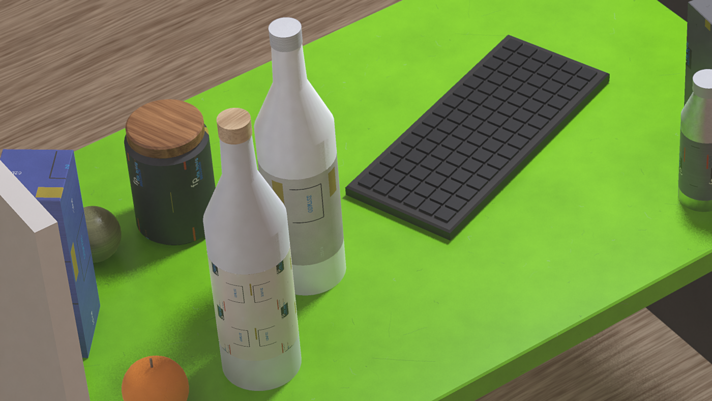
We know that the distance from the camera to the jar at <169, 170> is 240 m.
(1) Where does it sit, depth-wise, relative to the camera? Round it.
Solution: Roughly 243 centimetres. The 240 m figure must have the wrong number or unit.
